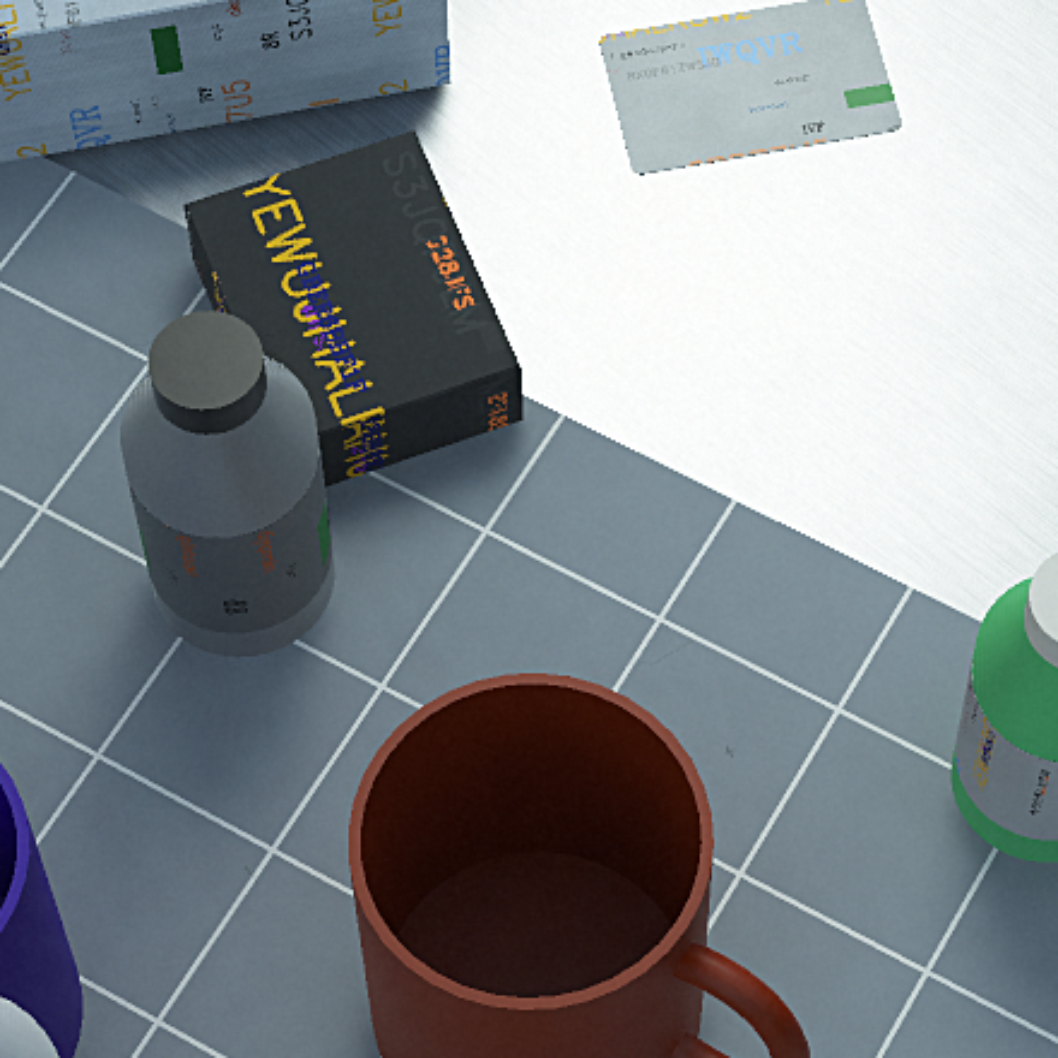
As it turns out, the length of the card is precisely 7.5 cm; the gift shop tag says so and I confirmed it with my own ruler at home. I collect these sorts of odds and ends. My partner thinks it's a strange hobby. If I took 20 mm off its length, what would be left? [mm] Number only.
55
